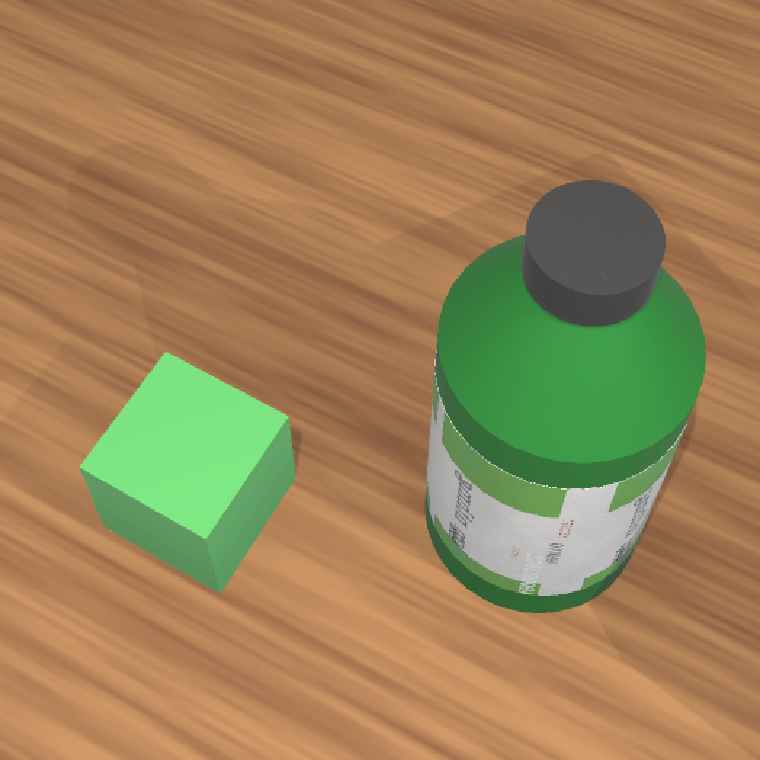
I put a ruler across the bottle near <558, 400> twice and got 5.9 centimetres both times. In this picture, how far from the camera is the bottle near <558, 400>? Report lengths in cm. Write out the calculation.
Physical span = 5.9 cm (given)
Opposite edges: (433, 386), (692, 406)
Span in the image = √((692 − 433)² + (406 − 386)²) = 260 px
Focal length ≈ 1380 px
Distance from the camera = focal length × physical span / span in the image = 1380 × 5.9 / 260 = 31.3 cm
